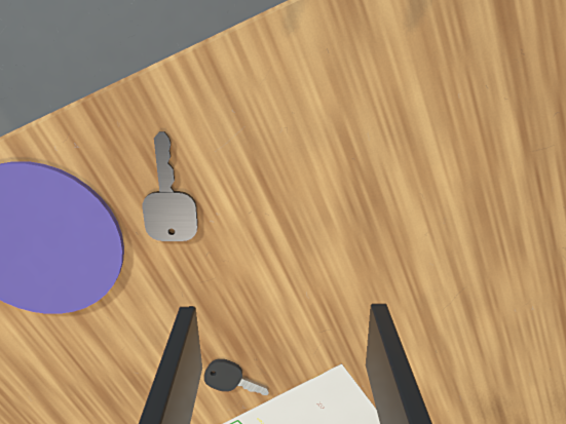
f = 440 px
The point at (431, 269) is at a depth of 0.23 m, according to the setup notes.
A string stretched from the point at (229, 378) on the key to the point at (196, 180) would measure 0.119 m.
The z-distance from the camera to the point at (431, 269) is 0.23 m.
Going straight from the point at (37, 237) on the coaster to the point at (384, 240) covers 0.17 m.
